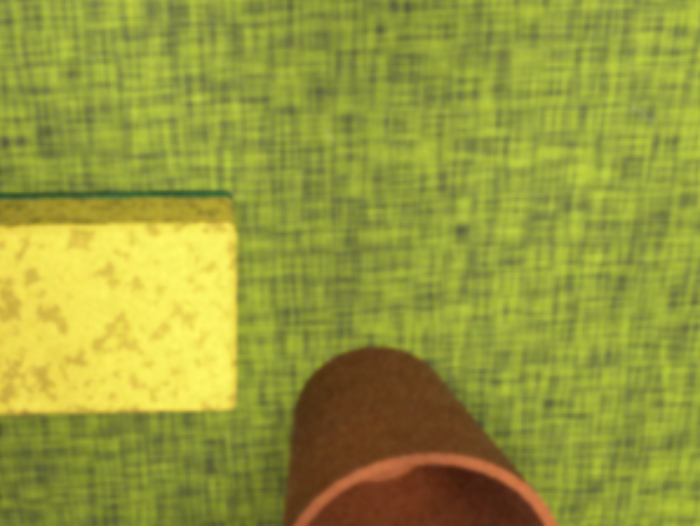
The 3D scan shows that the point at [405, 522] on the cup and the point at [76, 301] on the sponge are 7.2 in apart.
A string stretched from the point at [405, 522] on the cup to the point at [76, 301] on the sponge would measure 7.2 in.
